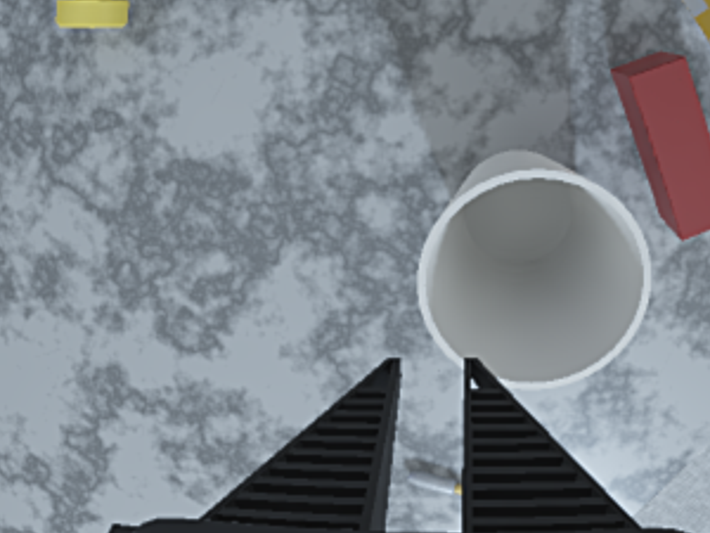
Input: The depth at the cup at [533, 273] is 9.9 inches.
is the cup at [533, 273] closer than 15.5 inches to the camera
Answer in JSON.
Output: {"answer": true}
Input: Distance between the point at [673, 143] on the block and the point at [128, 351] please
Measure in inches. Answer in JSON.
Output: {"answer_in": 9.2}
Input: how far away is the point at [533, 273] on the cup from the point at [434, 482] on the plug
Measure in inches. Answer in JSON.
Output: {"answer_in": 4.1}
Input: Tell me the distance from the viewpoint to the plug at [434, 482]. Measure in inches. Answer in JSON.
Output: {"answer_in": 11.7}
